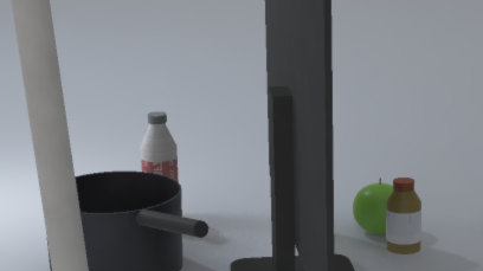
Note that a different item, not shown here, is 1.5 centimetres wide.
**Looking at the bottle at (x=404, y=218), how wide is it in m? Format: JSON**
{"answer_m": 0.05}

